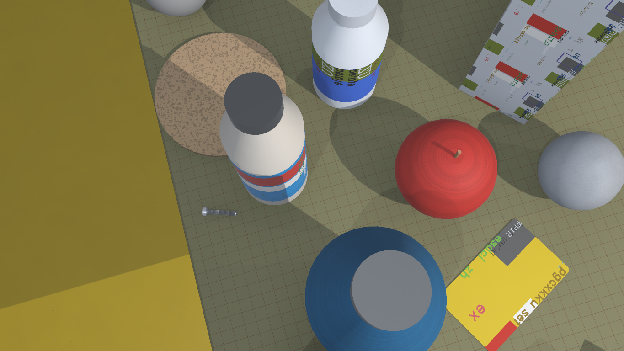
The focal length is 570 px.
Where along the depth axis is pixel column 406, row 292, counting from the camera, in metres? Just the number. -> 0.214
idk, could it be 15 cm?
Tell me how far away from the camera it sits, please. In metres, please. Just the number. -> 0.214
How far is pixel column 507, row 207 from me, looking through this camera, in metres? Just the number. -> 0.431
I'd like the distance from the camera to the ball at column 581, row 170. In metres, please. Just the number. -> 0.382
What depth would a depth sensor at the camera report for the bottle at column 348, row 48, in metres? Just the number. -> 0.361
